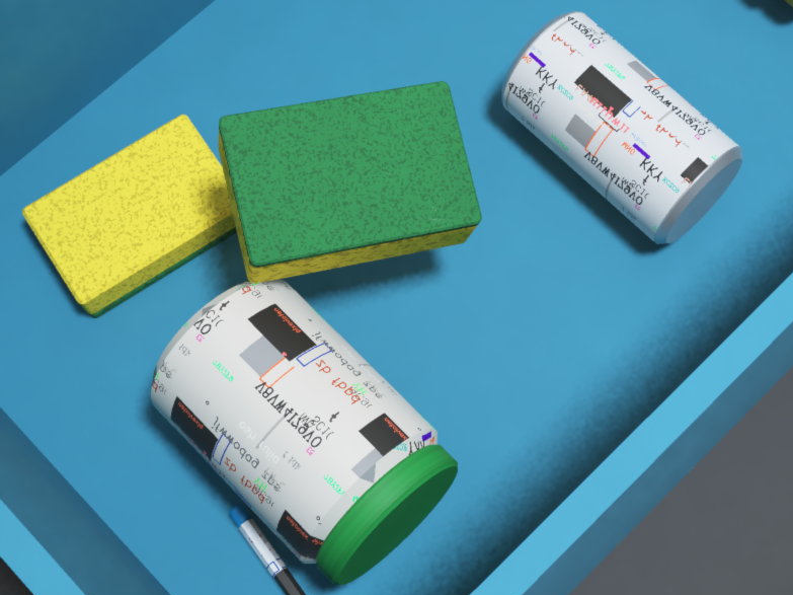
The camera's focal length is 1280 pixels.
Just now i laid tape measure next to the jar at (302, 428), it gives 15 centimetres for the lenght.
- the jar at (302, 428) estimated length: 15 centimetres
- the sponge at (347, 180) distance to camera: 59 centimetres
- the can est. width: 6 centimetres
